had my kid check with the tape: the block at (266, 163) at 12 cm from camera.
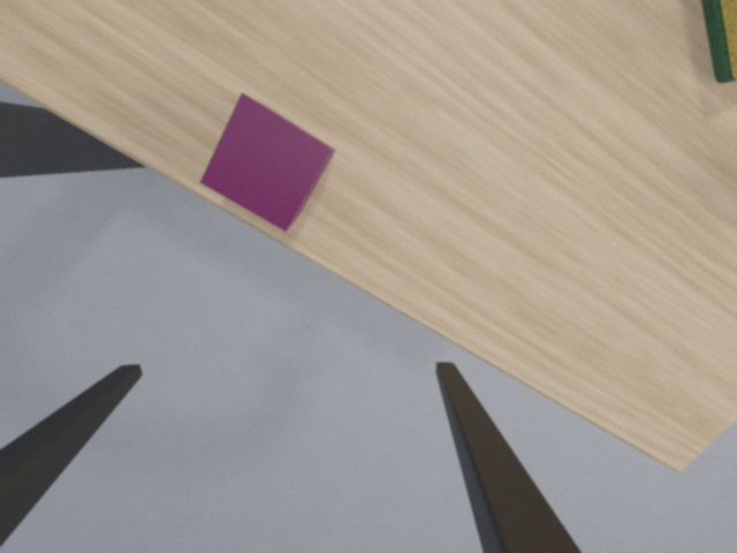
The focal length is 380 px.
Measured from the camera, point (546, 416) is 108.3 cm away.
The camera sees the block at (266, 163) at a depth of 12 cm.
